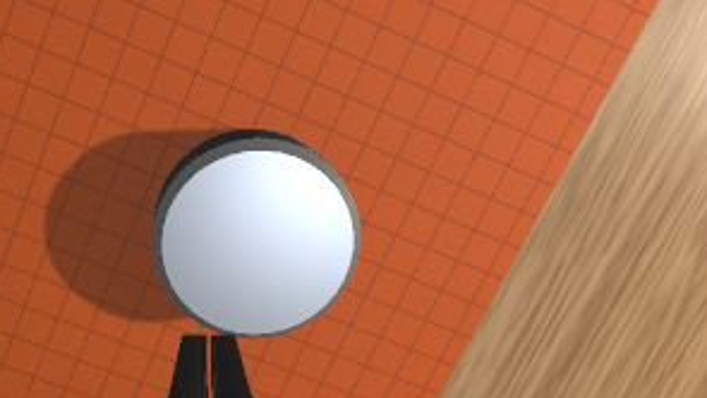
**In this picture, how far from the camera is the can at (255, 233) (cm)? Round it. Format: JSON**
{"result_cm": 27}

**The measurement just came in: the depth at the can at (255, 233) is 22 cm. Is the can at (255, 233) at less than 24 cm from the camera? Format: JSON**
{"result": true}

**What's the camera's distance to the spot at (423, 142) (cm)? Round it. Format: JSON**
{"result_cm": 26}

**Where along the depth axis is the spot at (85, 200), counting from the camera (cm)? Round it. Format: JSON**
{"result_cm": 23}

